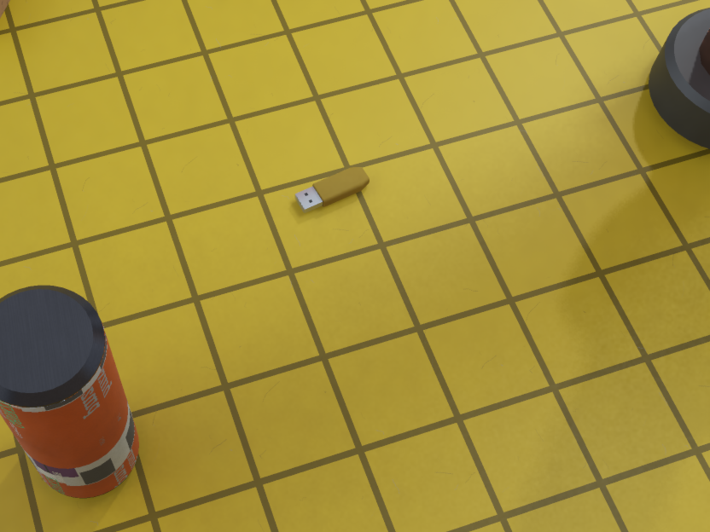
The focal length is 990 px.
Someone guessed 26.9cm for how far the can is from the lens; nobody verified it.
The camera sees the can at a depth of 38cm.
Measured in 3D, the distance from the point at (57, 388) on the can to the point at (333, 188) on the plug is 24.7cm.
